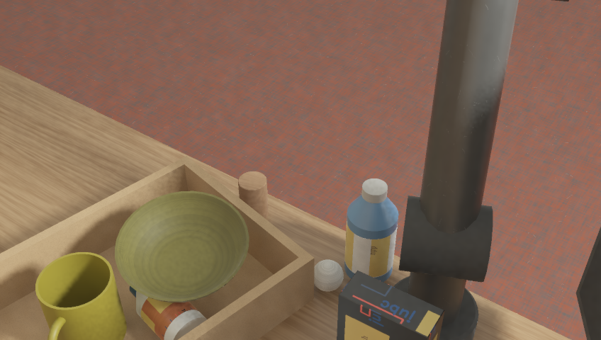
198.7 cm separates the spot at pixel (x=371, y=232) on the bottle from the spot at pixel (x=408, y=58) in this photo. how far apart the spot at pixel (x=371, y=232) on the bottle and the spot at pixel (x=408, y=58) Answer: 198.7 cm
